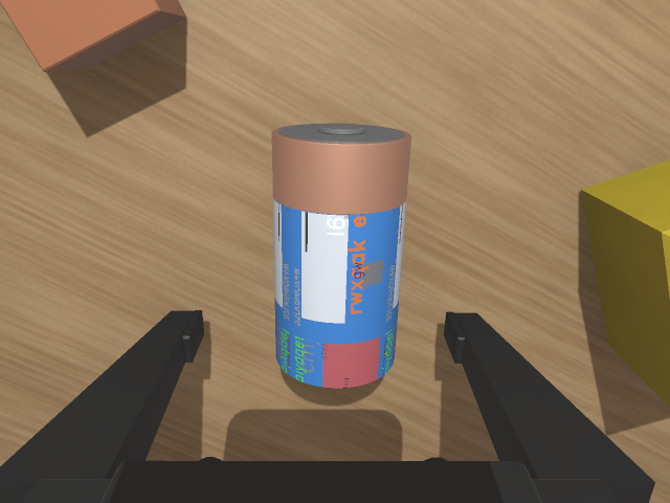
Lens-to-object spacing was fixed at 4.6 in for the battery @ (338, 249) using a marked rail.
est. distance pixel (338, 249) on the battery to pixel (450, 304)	2.3 in.
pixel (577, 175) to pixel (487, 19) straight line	2 in.
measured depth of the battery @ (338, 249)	4.6 in.
